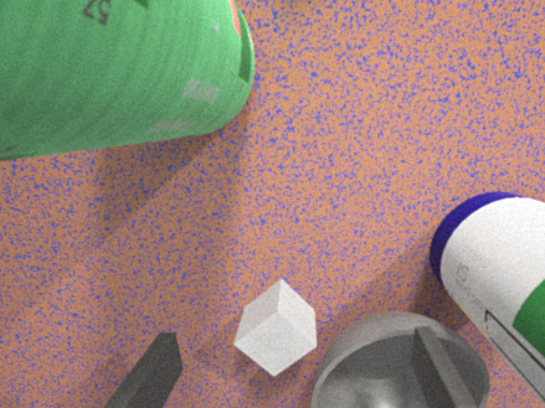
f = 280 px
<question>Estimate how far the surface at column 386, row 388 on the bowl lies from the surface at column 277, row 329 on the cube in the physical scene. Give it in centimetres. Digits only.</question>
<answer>10.2</answer>
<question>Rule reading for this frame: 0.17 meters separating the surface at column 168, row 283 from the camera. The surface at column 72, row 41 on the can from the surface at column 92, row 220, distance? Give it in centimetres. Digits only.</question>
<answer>14.7</answer>
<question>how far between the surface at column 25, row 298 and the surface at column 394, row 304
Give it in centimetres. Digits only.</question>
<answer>21.4</answer>
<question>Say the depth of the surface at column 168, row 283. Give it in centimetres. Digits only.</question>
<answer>17</answer>
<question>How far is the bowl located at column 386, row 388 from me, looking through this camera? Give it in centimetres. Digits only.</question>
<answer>16.7</answer>
